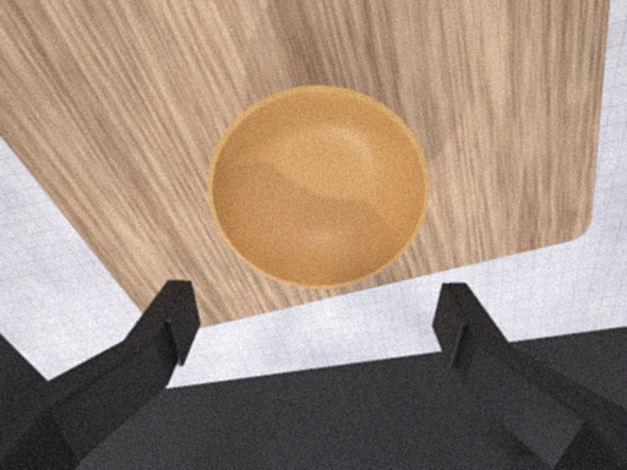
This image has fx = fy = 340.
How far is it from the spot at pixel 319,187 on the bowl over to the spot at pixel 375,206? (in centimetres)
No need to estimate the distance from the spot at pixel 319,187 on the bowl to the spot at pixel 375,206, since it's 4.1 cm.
4.1 cm
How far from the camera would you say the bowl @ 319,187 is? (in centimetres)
Depth: 23.8 cm.
